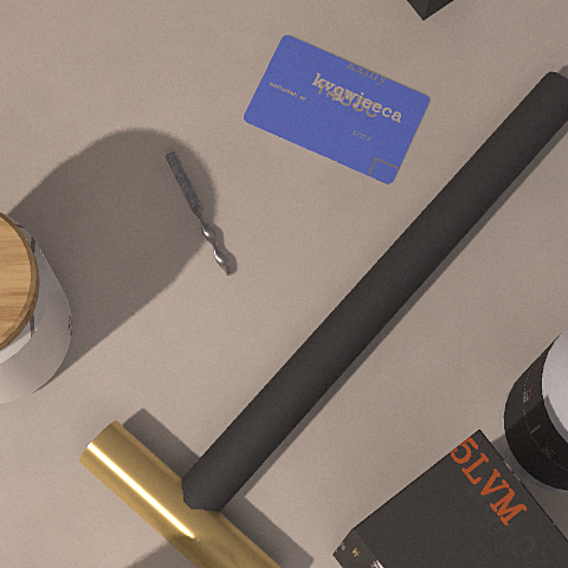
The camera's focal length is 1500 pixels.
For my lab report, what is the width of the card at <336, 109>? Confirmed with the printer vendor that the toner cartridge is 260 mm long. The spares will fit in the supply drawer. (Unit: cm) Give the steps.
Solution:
Depth ≈ 79.4 cm
Opposite edges: (316, 153), (355, 64)
Size in pixels = √((355 - 316)² + (153 - 64)²) = 97 px
True size = depth · size in pixels / focal length = 79.4 · 97 / 1500 = 5.1 cm
